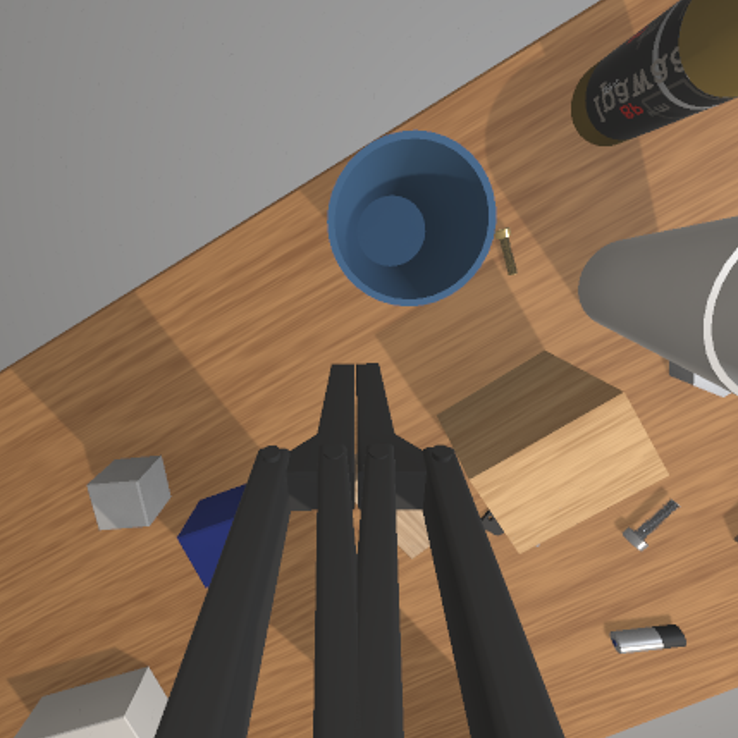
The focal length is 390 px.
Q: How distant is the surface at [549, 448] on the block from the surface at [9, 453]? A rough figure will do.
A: It's about 14 inches.
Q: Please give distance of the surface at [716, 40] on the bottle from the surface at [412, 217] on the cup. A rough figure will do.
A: I get 6 inches.
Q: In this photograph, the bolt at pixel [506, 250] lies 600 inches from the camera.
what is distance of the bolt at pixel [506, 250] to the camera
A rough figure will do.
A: I think there's been a mix-up: it looks like 10 inches, not 600 inches.
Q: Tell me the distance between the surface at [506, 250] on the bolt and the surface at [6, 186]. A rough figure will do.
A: Somewhere around 58 inches.
